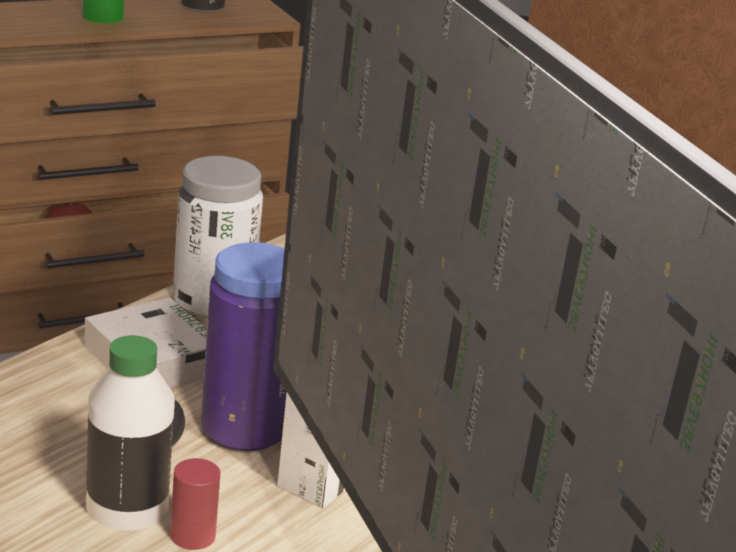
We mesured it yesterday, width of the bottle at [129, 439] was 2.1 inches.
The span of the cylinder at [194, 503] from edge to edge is 1.1 inches.
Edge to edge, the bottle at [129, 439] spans 2.1 inches.
